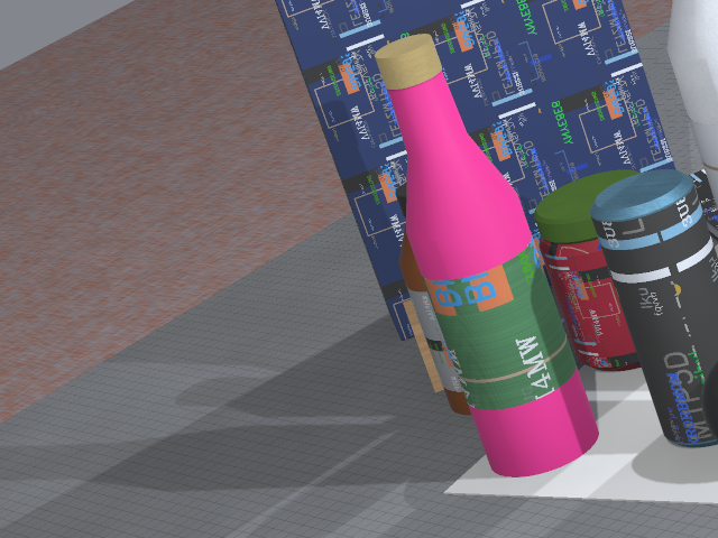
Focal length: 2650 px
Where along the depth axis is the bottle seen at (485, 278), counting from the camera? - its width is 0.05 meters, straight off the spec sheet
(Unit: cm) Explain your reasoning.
True span = 5.0 cm (given)
Edge pixels: (421, 273), (530, 235)
Apparent span = √((530 − 421)² + (273 − 235)²) = 115 px
Distance from the camera = focal length × true span / apparent span = 2650 × 5.0 / 115 = 115.2 cm
